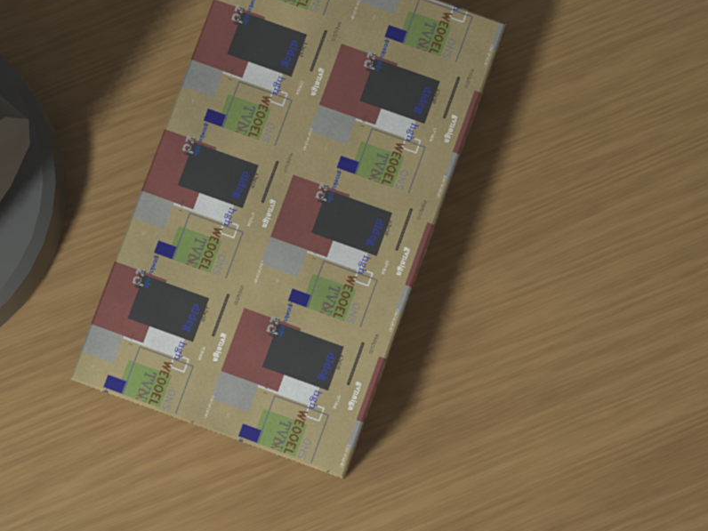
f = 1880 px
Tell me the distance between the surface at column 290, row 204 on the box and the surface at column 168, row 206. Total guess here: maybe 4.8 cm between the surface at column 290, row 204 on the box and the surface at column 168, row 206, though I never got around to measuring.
4.3 cm
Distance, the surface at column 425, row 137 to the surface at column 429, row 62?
2.7 cm
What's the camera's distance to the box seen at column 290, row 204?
66.3 cm
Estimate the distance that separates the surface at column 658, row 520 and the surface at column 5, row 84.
29.2 cm
